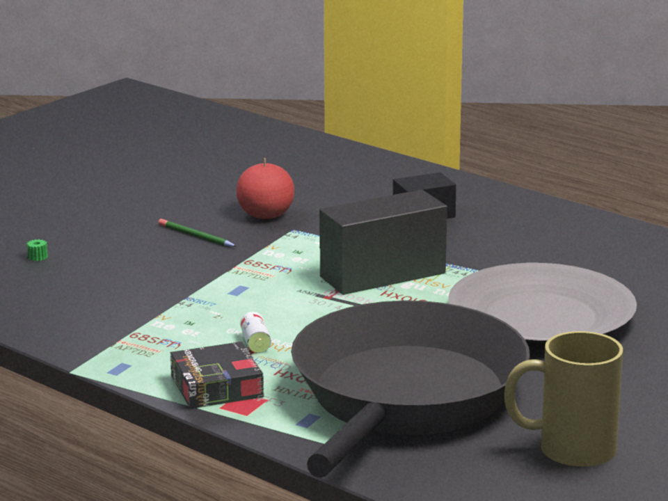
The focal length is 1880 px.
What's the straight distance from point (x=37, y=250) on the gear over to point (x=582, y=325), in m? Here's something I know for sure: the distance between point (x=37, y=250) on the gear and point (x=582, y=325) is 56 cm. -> 0.56
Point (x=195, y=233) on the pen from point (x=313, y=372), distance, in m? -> 0.36
